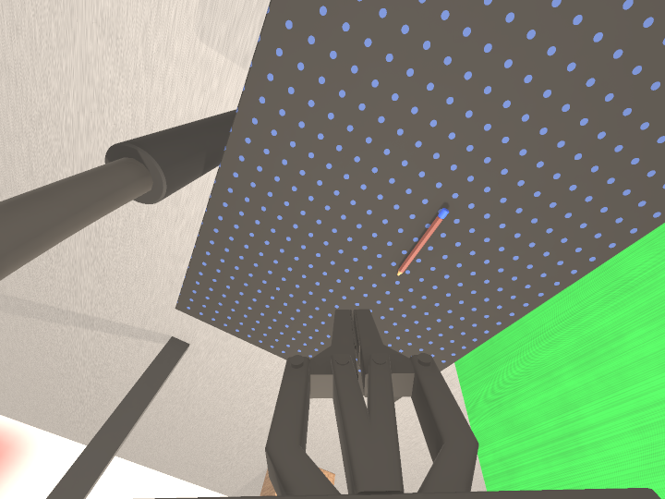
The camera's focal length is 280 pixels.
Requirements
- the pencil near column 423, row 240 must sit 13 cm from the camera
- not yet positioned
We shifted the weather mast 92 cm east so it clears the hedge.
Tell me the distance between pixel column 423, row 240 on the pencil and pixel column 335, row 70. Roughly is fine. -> 24 cm
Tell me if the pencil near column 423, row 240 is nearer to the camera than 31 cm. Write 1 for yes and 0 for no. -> 0
